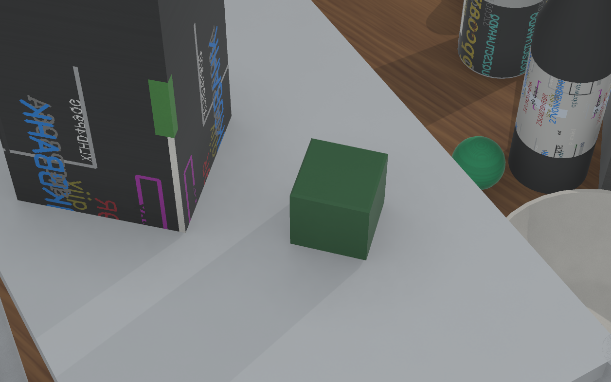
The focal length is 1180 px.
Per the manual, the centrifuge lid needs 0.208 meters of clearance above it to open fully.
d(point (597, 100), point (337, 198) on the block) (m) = 0.393
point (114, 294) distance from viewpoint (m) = 0.477
